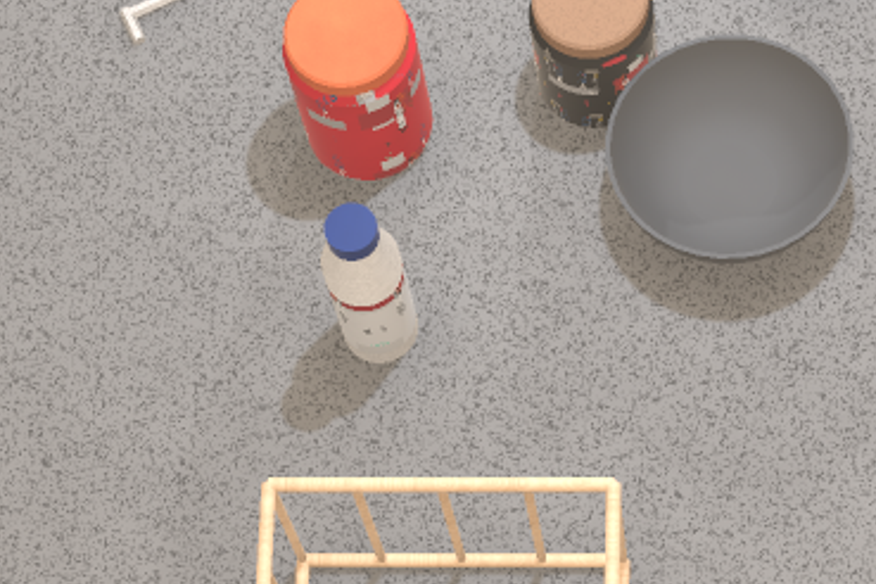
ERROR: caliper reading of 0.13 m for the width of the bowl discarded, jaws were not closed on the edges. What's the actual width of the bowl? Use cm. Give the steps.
Depth ≈ 173.8 cm
Edges: (606, 148), (853, 148)
Size in the image = 853 − 606 = 247 px
Focal length ≈ 2900 px
Actual size = depth × size in the image / focal length = 173.8 × 247 / 2900 = 14.8 cm
